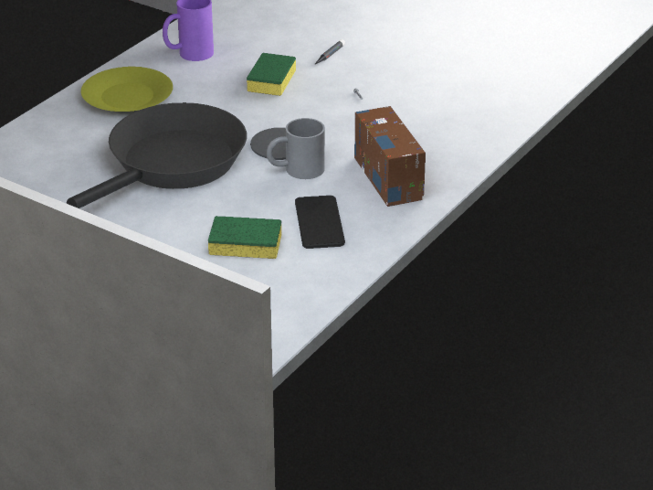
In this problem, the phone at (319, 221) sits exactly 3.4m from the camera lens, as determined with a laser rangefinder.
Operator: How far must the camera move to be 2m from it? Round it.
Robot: 1.4m.
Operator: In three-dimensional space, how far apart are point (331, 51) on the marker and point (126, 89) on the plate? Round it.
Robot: Approximately 0.5m.
